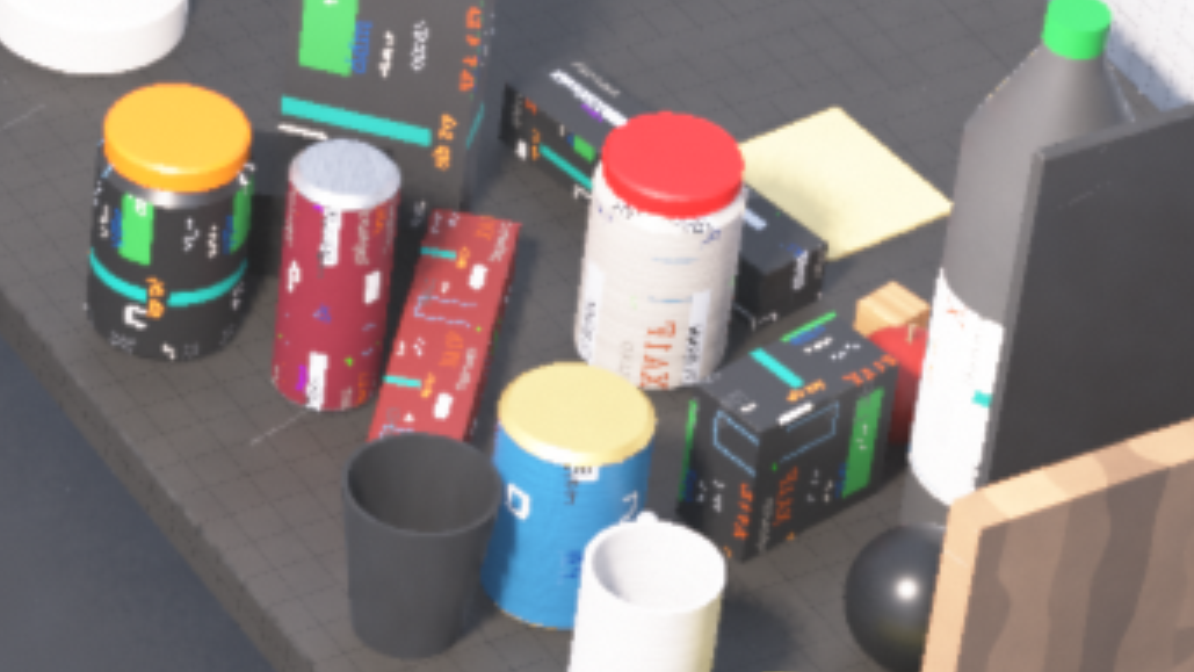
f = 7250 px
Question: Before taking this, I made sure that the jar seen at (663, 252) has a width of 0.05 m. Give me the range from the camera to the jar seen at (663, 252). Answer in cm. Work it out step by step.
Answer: Actual span = 5.0 cm (given)
Endpoints: (585, 241), (737, 263)
Span in pixels = √((737 - 585)² + (263 - 241)²) = 154 px
Distance = focal length × actual span / span in pixels = 7250 × 5.0 / 154 = 235.4 cm
